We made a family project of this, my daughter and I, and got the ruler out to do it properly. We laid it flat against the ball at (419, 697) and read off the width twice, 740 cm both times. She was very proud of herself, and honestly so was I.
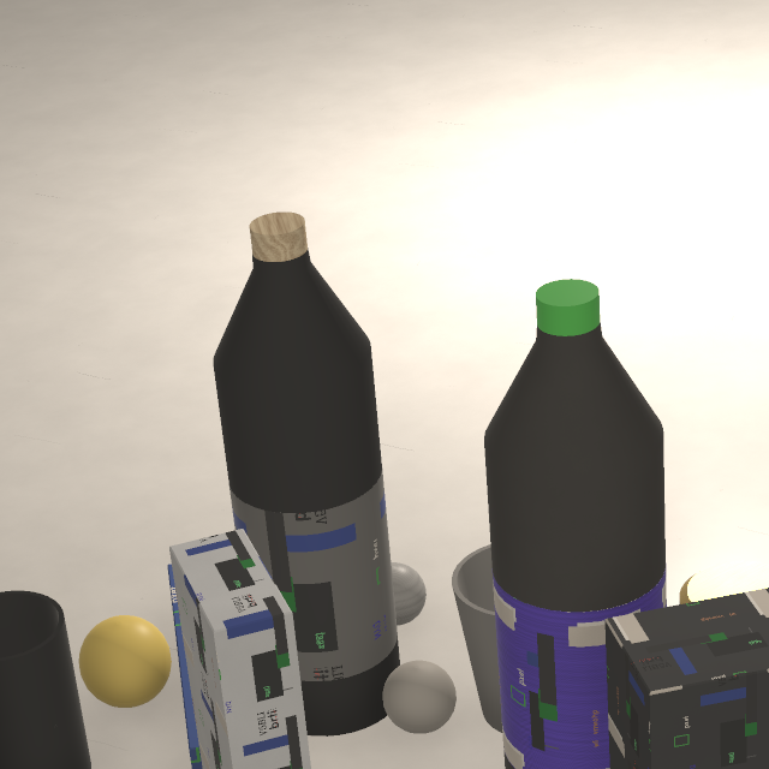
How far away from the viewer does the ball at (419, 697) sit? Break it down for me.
740 cm can't be right, so I'll go by the picture.
Actual size ≈ 4.2 cm
Endpoints: (382, 697), (455, 697)
Size in the image = 455 − 382 = 73 px
Focal length ≈ 2160 px
Distance = focal length × actual size ÷ size in the image = 2160 × 4.2 ÷ 73 = 124.3 cm
